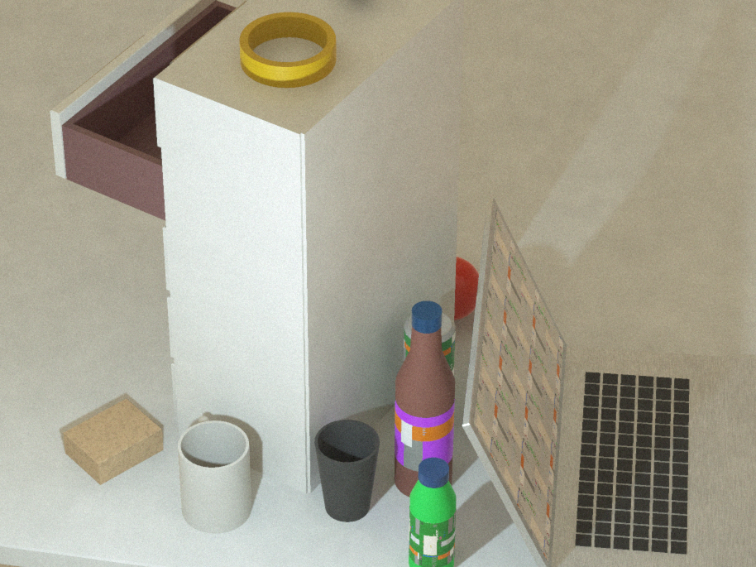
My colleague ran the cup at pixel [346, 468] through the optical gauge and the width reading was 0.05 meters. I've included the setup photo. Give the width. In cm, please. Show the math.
Actual span ≈ 5.0 cm (given)
Answer: 5.0 cm
